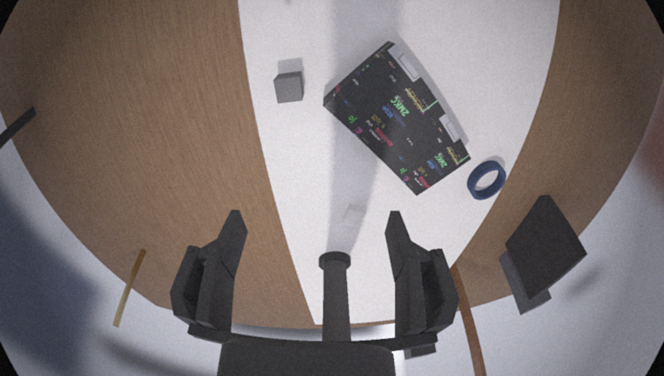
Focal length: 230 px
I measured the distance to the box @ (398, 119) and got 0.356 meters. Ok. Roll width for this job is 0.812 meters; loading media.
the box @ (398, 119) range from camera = 0.356 meters
